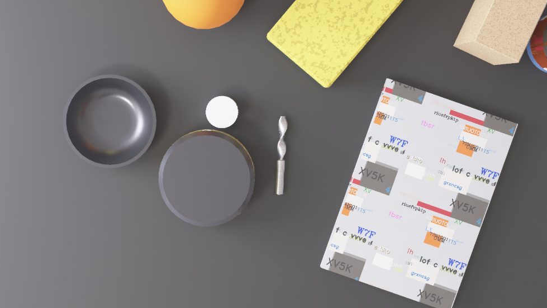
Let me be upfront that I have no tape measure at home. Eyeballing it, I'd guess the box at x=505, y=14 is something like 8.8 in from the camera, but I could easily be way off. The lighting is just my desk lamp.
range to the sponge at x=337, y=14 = 39 in
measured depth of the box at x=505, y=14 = 36.3 in
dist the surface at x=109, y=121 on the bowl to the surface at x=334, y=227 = 8.9 in
